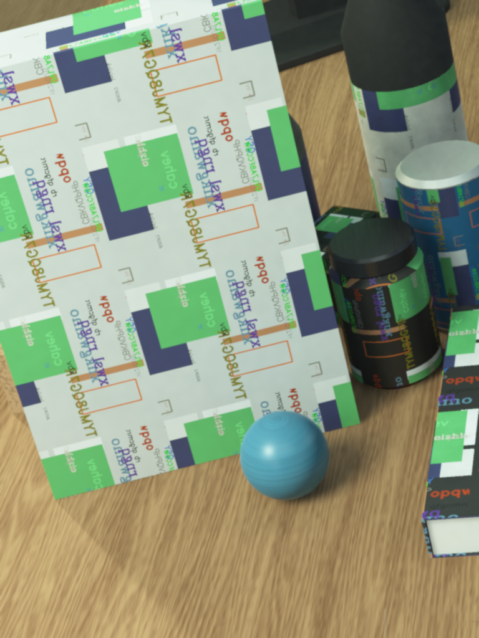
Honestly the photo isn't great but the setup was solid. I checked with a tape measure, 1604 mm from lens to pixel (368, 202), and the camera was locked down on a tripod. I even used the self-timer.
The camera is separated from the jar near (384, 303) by 1290 mm.
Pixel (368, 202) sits 1604 mm from the camera.
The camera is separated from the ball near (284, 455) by 1209 mm.
